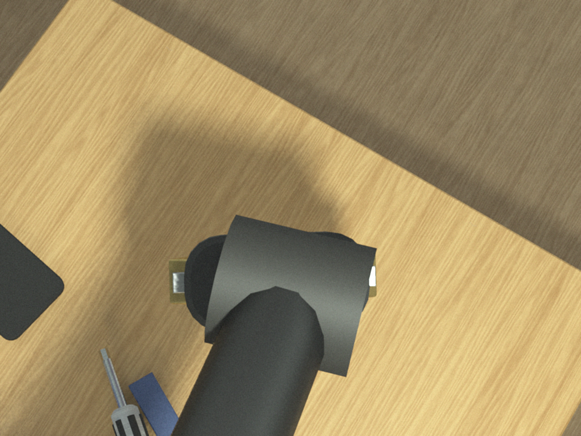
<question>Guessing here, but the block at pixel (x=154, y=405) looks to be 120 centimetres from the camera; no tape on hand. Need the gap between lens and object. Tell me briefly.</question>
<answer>It's about 121.3 centimetres away.</answer>
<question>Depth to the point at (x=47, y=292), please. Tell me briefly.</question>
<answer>Estimated at 124.7 centimetres.</answer>
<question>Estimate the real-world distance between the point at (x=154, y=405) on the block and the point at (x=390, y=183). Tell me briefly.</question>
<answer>About 29.1 centimetres, straight-line.</answer>
